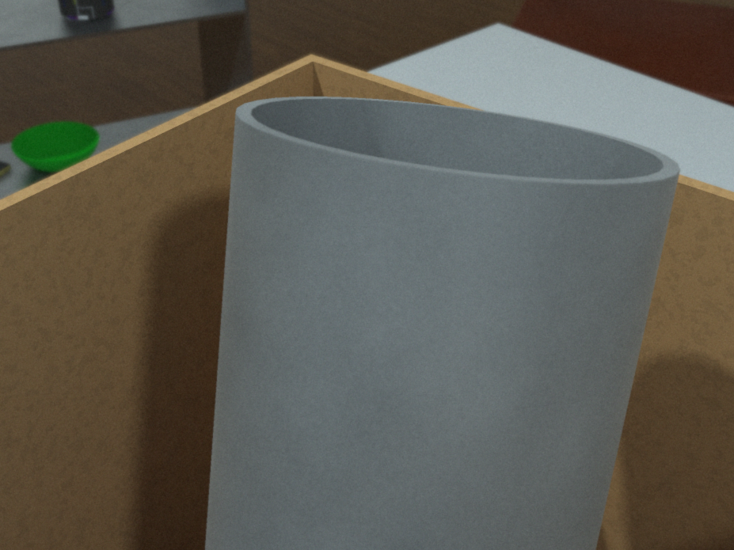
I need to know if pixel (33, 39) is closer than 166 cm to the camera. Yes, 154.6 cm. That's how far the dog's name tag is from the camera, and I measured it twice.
yes
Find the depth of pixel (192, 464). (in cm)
34.4
